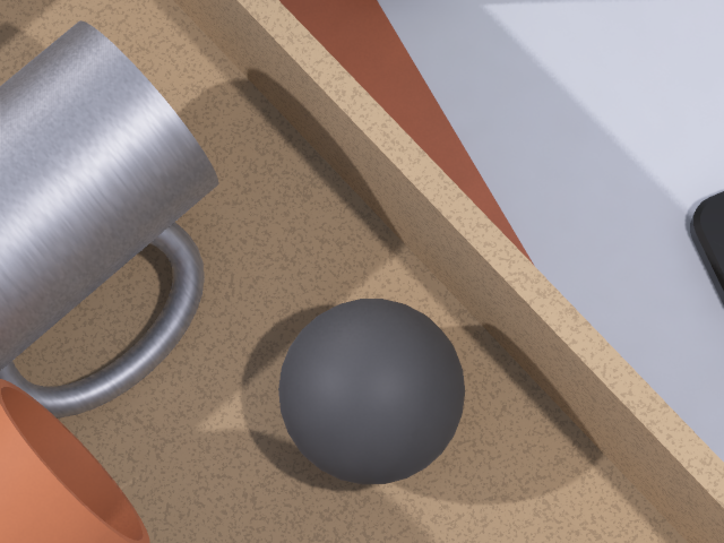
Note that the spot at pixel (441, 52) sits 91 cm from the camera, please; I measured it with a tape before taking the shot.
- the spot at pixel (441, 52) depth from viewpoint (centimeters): 91
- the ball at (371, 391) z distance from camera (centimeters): 80
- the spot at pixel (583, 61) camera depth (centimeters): 91
